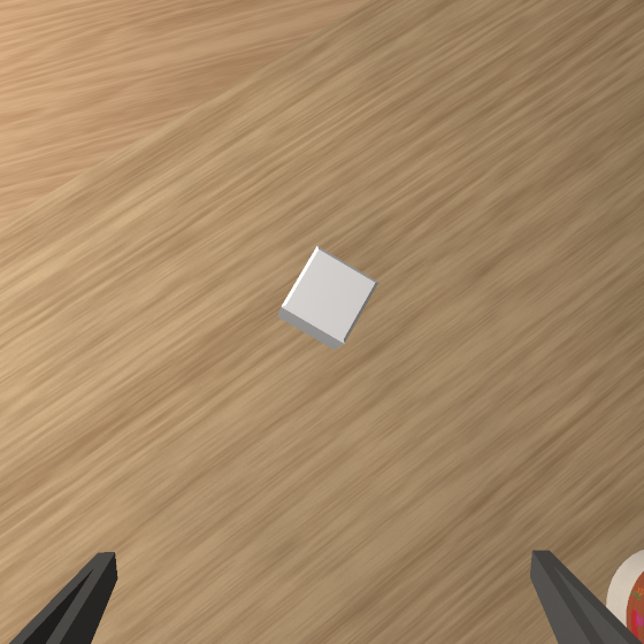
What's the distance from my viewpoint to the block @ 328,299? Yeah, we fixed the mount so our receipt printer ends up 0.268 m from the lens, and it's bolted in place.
Roughly 0.257 m
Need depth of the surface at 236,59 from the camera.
Roughly 0.298 m
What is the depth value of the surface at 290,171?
Roughly 0.293 m
